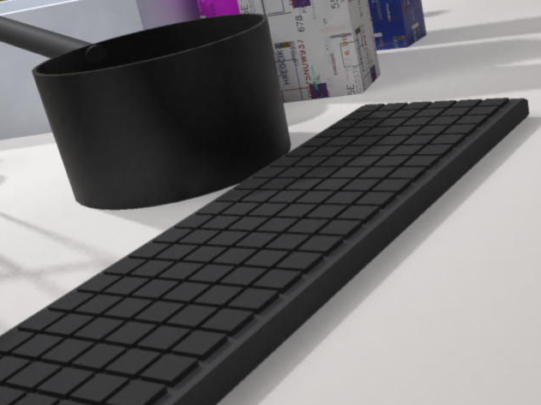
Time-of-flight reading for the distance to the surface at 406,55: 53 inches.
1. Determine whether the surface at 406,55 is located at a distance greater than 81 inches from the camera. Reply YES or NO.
NO
